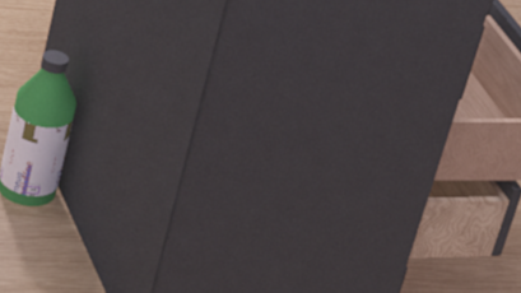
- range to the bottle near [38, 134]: 248 cm
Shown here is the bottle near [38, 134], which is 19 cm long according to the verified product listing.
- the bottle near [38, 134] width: 7 cm
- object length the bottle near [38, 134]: 19 cm
